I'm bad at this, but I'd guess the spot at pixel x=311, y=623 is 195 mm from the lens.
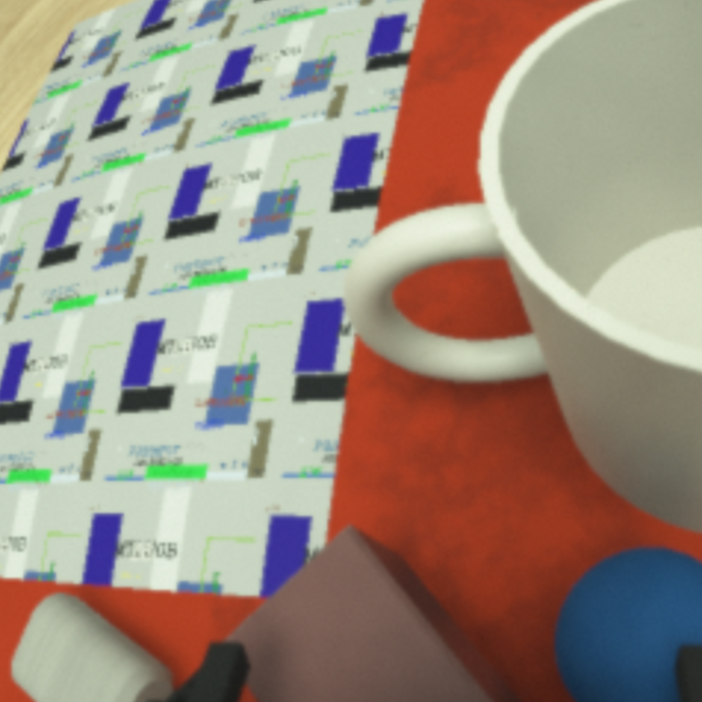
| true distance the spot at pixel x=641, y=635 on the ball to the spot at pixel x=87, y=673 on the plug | 144 mm. |
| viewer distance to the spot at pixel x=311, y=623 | 153 mm. |
